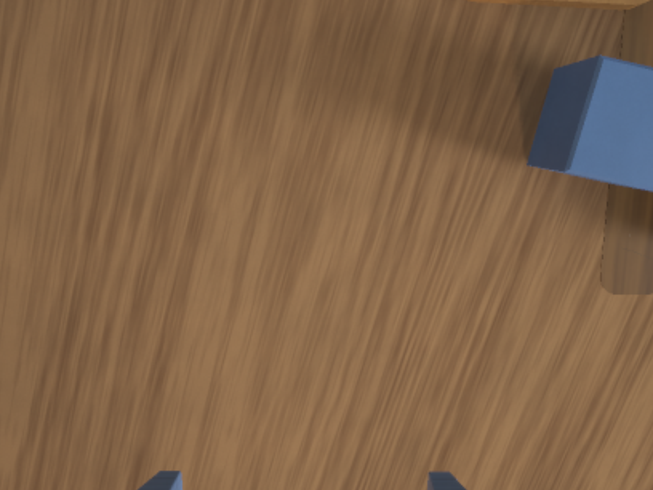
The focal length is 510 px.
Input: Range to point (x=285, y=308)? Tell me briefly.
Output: Somewhere near 10.7in.
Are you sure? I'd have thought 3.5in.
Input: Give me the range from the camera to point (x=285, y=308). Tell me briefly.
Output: 10.7in, roughly.
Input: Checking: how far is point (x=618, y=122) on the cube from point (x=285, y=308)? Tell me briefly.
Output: Close to 7in.
